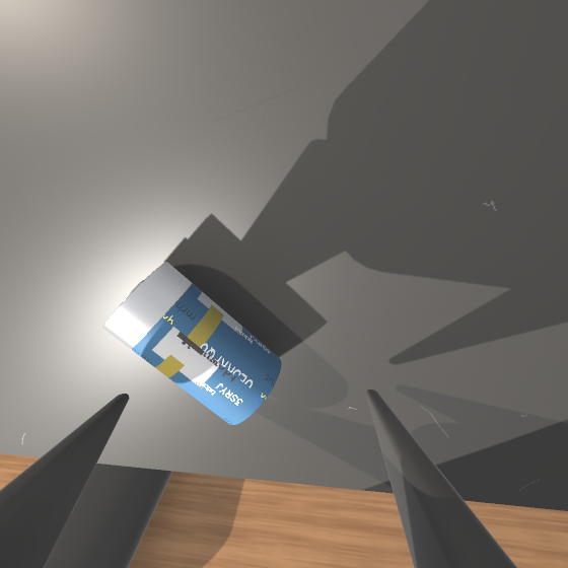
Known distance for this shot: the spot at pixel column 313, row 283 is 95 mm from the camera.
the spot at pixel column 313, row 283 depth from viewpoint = 95 mm.
